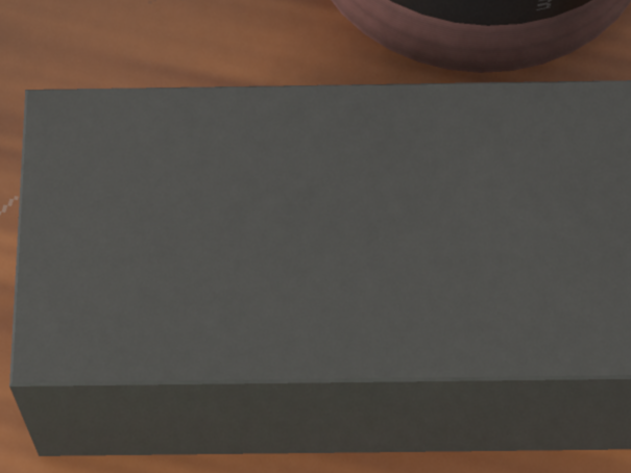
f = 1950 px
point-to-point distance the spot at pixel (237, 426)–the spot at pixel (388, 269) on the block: 3 centimeters
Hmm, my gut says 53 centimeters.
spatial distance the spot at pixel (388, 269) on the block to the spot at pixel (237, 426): 3 centimeters
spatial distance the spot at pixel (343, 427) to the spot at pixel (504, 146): 5 centimeters
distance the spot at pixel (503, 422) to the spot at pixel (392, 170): 4 centimeters
